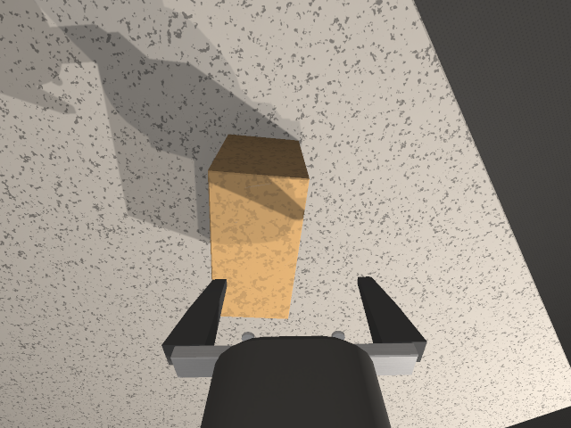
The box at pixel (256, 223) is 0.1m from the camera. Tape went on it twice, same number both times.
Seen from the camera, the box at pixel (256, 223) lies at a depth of 0.1m.
